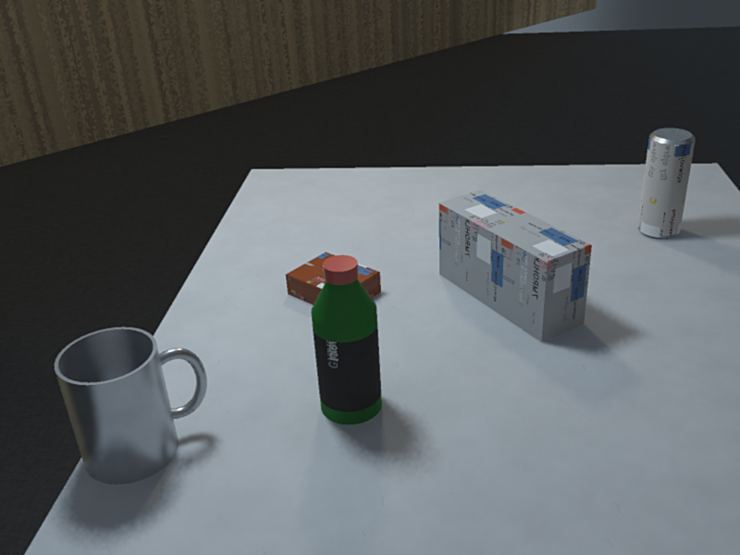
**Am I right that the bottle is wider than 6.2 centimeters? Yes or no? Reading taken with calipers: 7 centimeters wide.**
yes

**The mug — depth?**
~78.6 centimeters

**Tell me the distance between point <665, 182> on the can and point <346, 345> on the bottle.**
~63.6 centimeters

